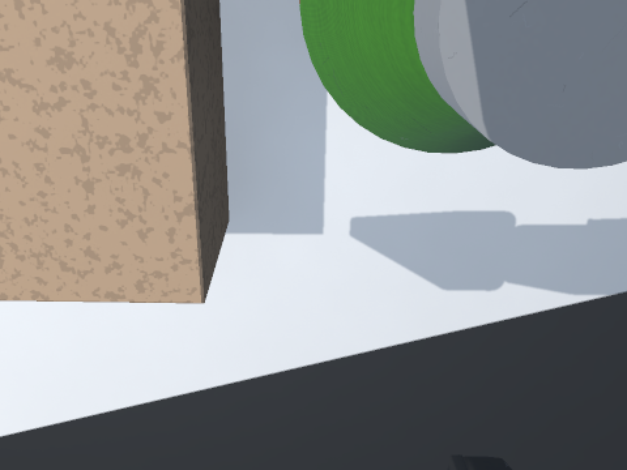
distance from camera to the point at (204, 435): 118 cm
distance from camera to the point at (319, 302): 26 cm
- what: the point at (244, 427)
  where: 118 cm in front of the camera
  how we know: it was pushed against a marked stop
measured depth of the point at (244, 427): 118 cm
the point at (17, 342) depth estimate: 27 cm
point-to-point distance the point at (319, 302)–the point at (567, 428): 111 cm
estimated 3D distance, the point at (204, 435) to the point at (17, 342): 99 cm
